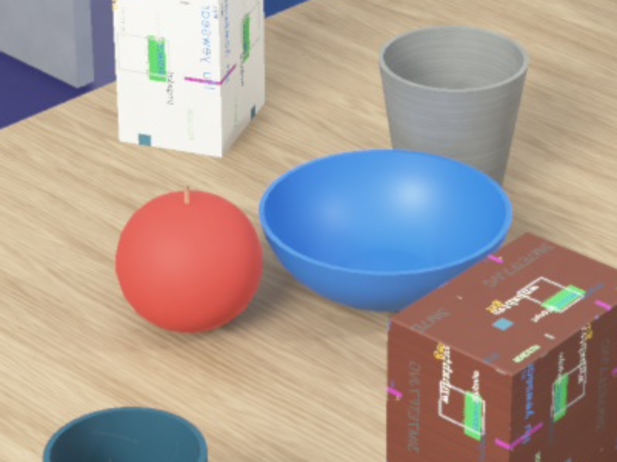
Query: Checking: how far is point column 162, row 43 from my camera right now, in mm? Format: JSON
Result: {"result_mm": 1423}
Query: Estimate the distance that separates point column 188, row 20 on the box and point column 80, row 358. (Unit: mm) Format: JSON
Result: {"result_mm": 246}
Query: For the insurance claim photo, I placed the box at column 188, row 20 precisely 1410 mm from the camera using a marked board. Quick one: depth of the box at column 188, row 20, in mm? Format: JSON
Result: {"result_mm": 1410}
